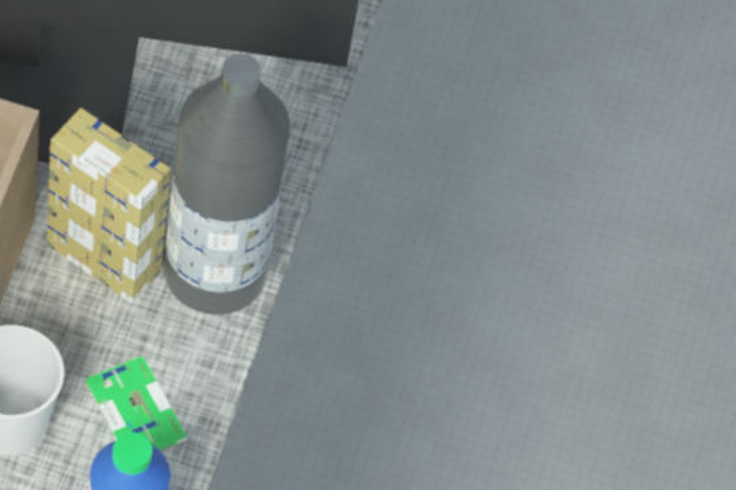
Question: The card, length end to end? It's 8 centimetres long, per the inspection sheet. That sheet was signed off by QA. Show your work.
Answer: Real size = 8.0 cm (as stated)
No estimate is needed, so the answer is 8.0 cm.
